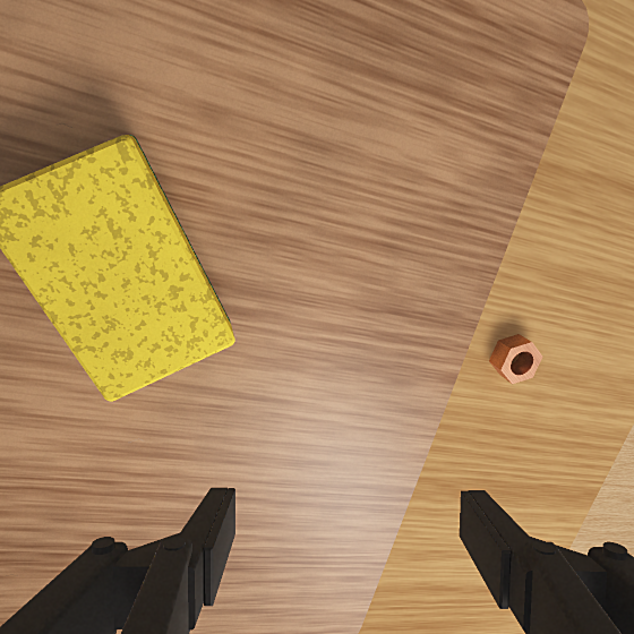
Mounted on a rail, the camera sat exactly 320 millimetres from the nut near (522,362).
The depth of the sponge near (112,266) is 215 millimetres.
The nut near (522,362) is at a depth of 320 millimetres.
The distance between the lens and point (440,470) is 342 millimetres.
